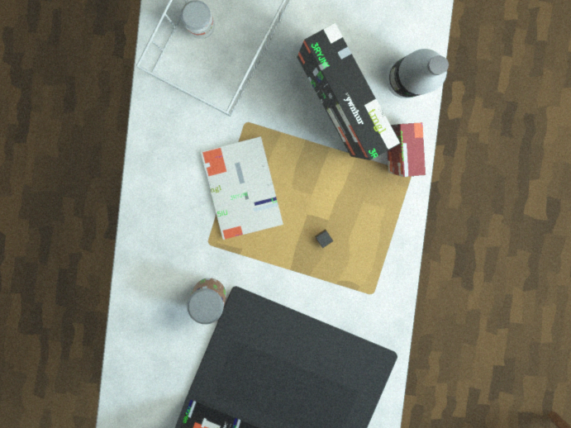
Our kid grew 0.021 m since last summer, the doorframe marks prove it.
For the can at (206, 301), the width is 0.06 m.
